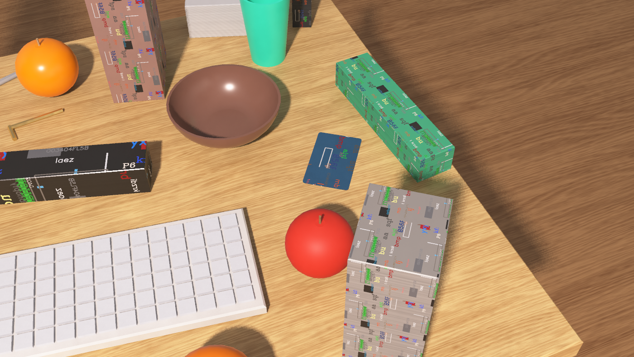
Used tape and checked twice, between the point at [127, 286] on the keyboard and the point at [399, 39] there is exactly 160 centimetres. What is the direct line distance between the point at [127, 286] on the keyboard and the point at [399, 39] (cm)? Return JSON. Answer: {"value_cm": 160}
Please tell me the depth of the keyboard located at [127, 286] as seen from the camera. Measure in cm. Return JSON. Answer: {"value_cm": 71.3}
